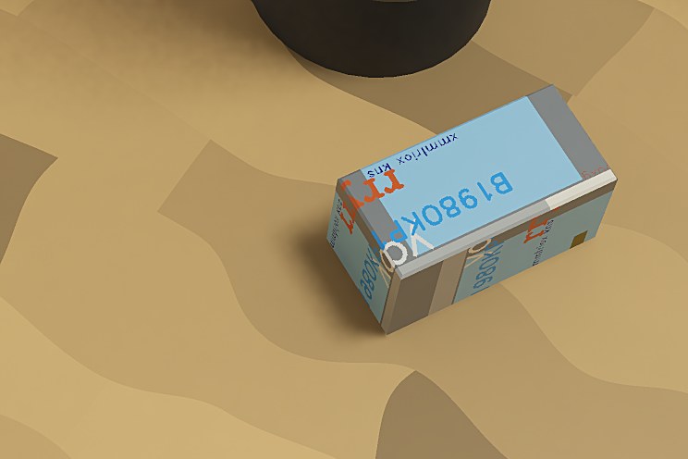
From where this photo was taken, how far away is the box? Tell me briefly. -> 659mm.
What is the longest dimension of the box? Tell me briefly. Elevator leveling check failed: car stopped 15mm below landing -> That's around 78mm.
